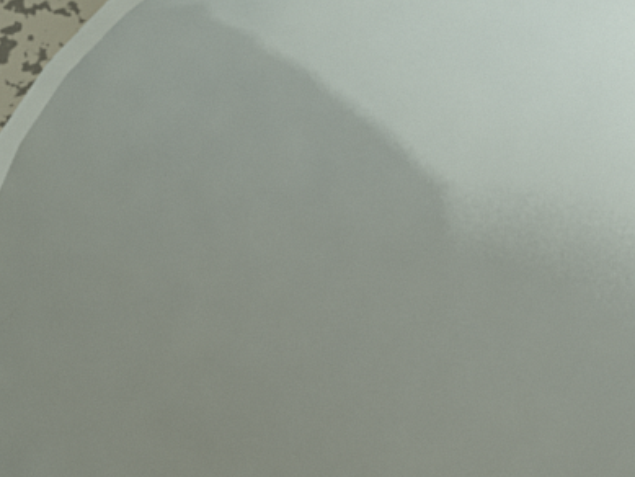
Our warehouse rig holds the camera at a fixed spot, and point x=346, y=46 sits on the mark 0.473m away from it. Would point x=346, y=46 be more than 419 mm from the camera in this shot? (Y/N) Y
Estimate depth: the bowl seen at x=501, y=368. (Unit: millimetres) The depth is 461 mm.
